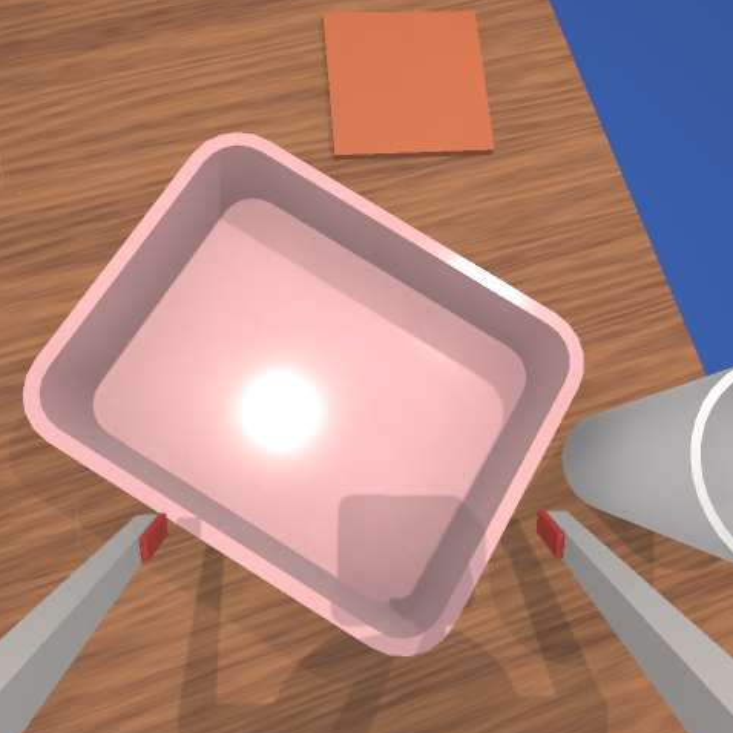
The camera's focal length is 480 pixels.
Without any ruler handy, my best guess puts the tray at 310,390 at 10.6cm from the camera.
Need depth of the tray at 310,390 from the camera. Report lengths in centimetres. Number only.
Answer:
22.4
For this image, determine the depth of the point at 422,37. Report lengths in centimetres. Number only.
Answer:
26.3
